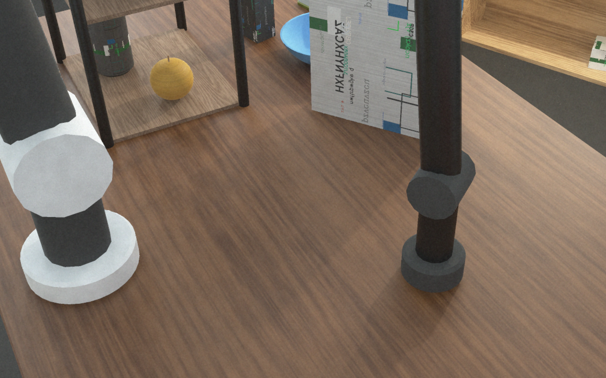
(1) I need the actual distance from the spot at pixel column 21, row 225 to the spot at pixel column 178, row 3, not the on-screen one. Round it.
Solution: 51 centimeters
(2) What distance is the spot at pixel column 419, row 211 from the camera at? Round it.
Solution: 84 centimeters
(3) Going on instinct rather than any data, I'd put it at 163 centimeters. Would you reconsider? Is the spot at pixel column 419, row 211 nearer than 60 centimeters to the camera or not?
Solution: no
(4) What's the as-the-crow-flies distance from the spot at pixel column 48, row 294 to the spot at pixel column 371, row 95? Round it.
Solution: 50 centimeters
